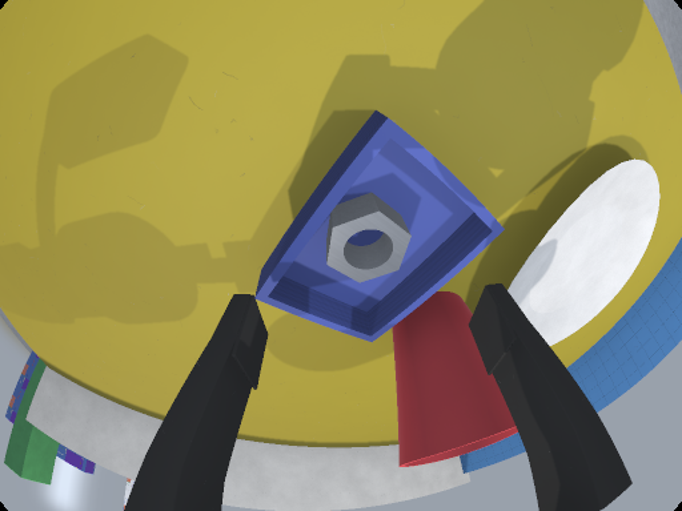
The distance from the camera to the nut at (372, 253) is 120 mm.
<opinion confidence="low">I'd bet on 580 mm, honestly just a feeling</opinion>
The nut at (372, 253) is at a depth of 120 mm.
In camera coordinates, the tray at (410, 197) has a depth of 111 mm.
